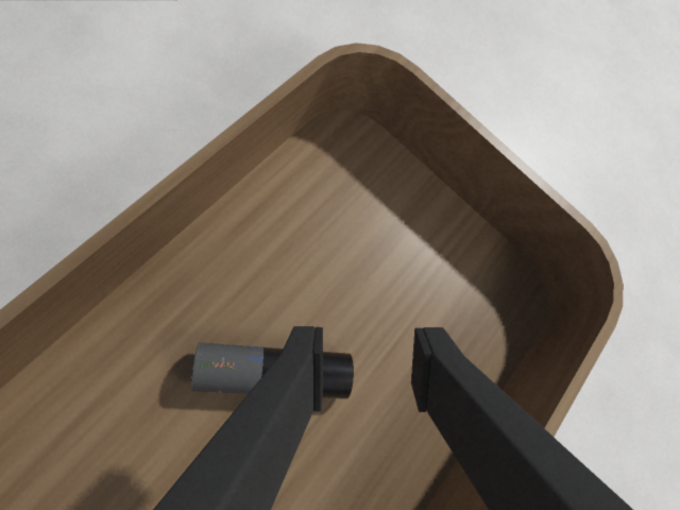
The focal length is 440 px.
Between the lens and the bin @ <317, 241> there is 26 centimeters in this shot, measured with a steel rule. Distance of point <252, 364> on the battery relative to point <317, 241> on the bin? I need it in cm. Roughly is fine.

Roughly 8 centimeters

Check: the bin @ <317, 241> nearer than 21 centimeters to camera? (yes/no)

No

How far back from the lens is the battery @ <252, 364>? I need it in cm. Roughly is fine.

Roughly 21 centimeters

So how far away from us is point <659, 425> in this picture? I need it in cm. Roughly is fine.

Roughly 28 centimeters

